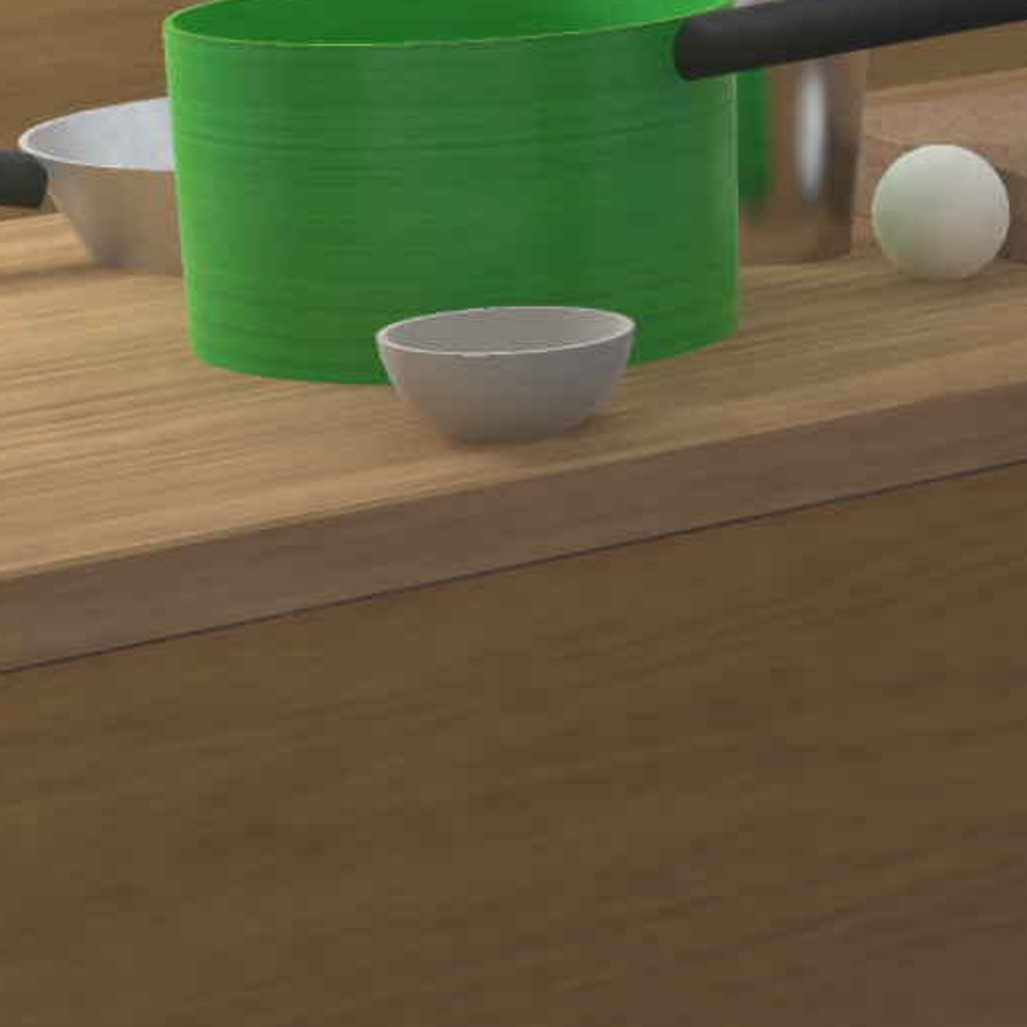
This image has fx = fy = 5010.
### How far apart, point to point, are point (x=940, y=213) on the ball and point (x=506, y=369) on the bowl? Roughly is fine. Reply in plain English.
About 29 centimeters, straight-line.

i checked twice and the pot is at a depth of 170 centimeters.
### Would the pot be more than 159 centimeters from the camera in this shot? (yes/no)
Yes.

